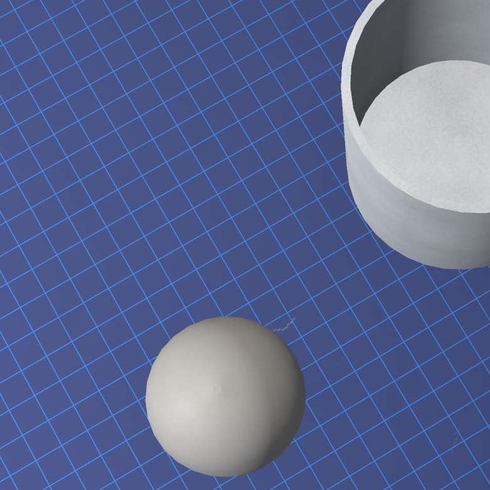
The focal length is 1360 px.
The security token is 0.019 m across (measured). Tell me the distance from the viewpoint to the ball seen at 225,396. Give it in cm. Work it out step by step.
Actual span ≈ 5.5 cm
Endpoints: (149, 374), (302, 418)
Span in the image = √((302 - 149)² + (418 - 374)²) = 159 px
Distance = focal length × actual span / span in the image = 1360 × 5.5 / 159 = 47.0 cm
